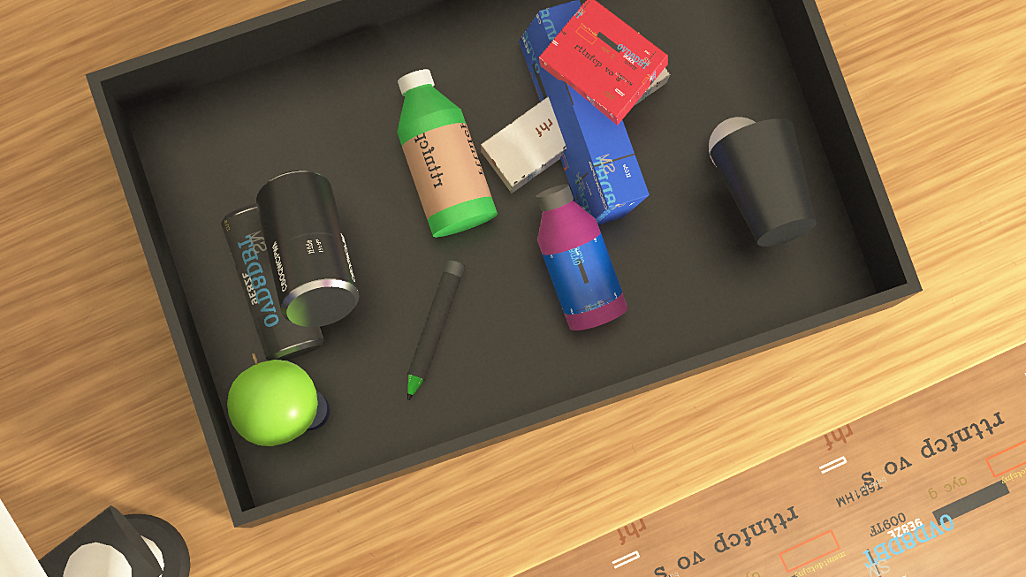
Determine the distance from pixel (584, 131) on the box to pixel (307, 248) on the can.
0.26 metres

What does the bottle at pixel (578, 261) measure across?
0.05 metres

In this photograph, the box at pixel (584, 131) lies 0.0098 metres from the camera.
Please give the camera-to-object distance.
That 0.0098 metres doesn't fit this picture. I'd estimate 1.7 metres.

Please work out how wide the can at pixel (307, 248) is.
0.06 metres

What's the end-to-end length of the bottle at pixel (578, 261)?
0.12 metres

